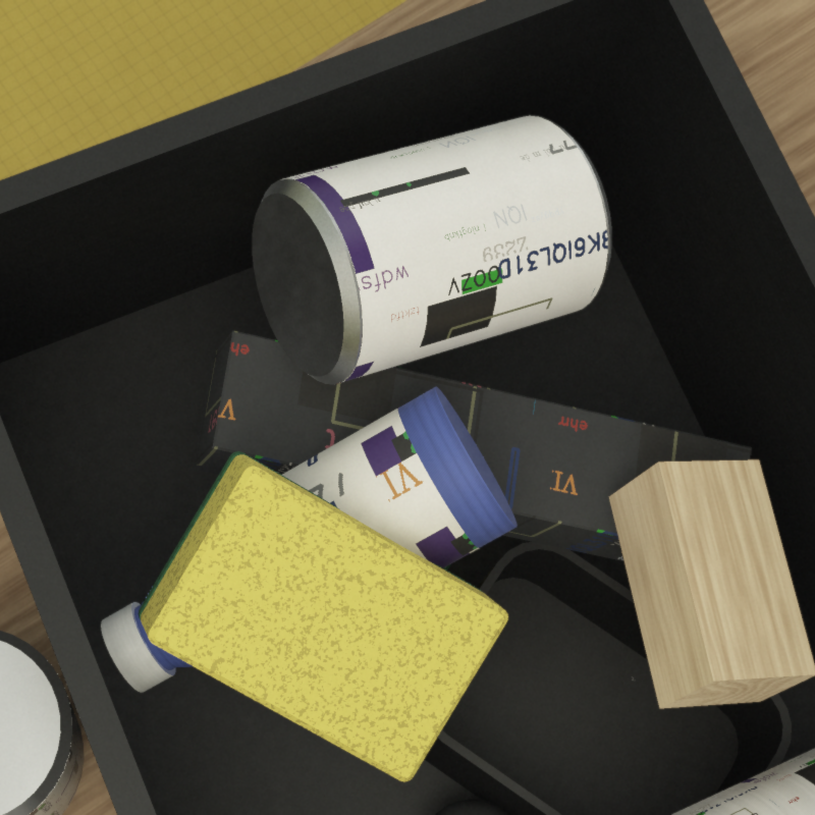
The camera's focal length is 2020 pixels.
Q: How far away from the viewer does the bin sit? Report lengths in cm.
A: 82.2cm
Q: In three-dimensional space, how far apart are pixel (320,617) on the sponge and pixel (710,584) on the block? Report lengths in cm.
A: 14cm
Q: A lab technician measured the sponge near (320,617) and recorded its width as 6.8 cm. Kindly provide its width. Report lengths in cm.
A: 6.8cm
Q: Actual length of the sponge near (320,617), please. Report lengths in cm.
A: 10.7cm
